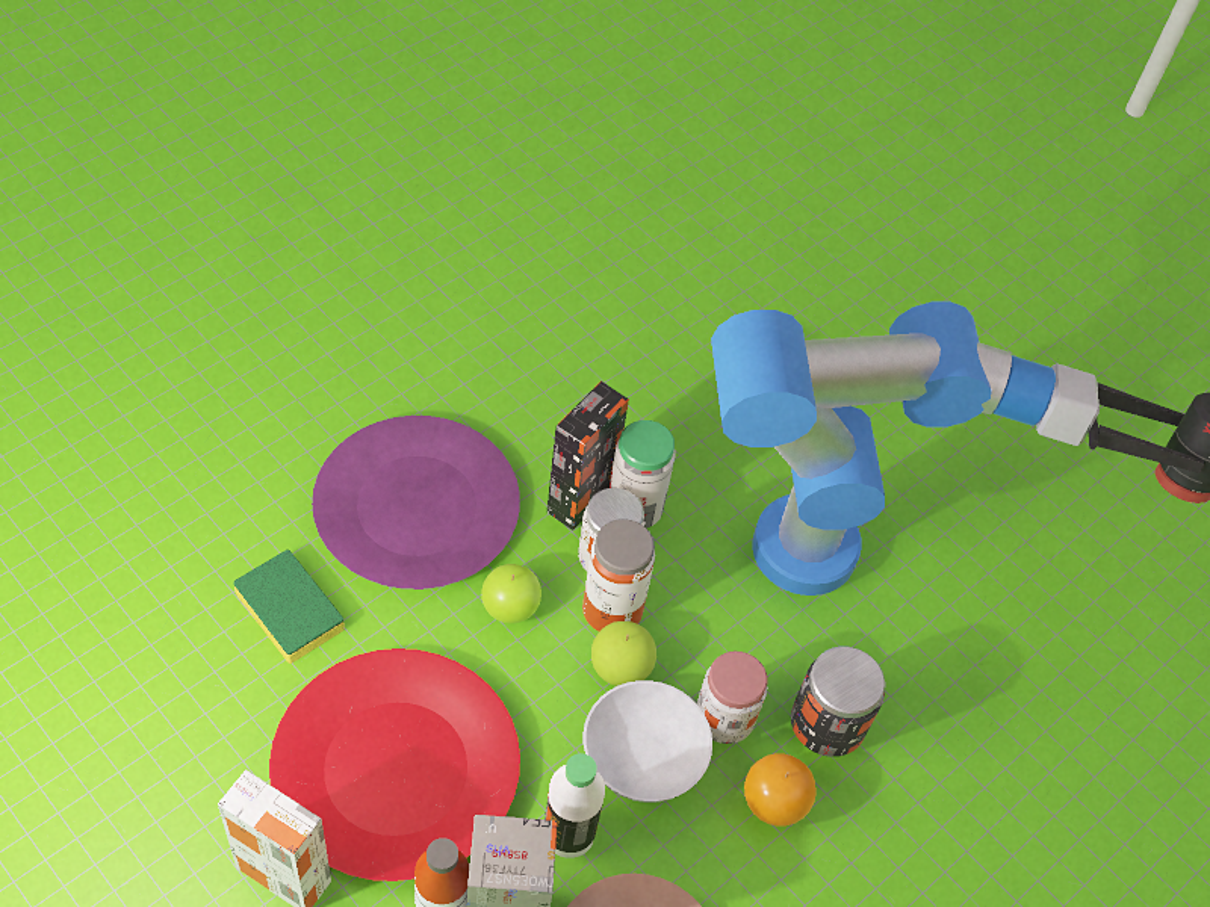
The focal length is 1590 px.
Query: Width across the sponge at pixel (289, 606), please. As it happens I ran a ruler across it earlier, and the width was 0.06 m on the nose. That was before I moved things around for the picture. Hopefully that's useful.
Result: 0.06 m
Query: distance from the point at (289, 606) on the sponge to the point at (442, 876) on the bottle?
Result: 0.32 m
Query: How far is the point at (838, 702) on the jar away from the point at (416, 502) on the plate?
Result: 0.44 m
